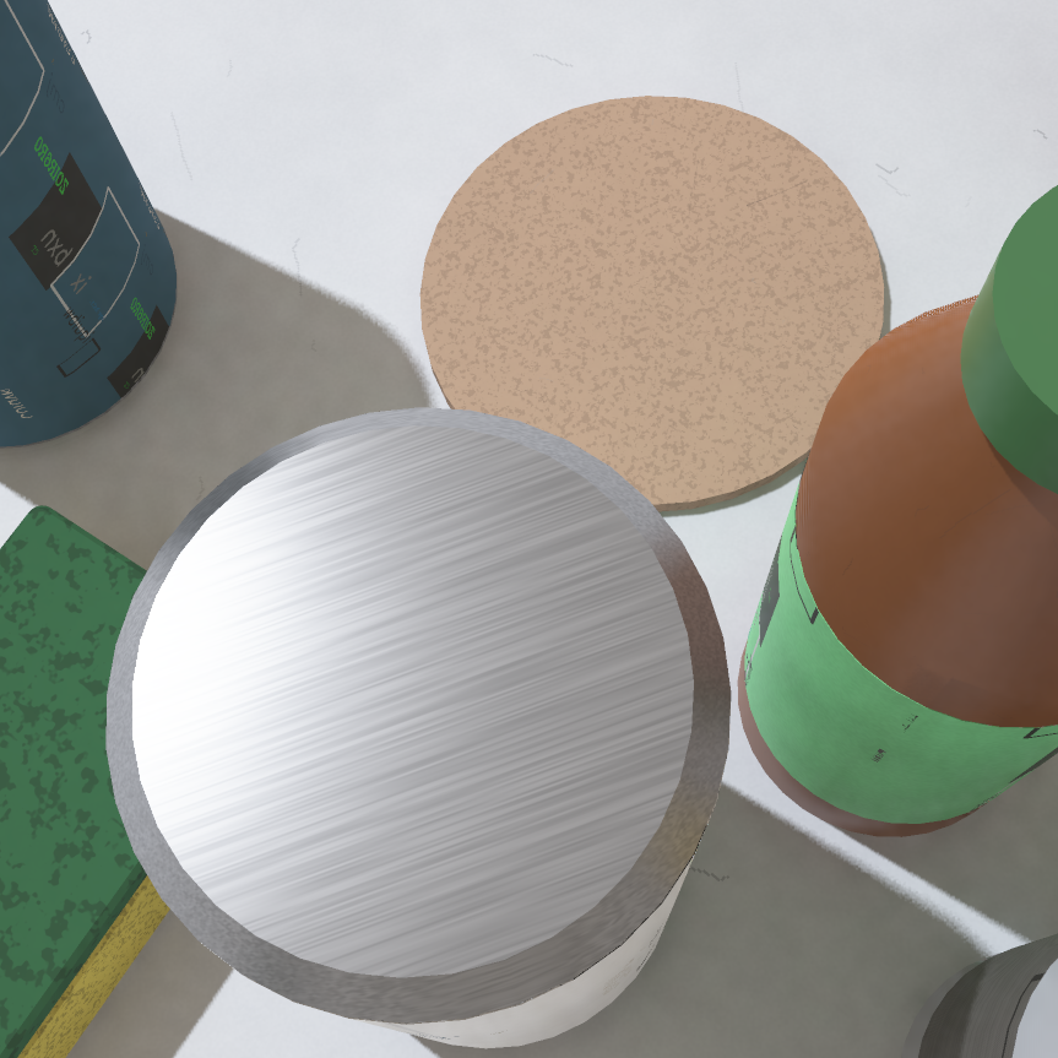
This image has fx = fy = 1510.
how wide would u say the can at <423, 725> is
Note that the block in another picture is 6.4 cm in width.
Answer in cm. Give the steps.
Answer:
Distance ≈ 15.7 cm
Opposite edges: (131, 601), (704, 830)
Apparent span = sqrt((704 - 131)^2 + (830 - 601)^2) = 617 px
Actual span = distance * apparent span / focal length = 15.7 * 617 / 1510 = 6.4 cm
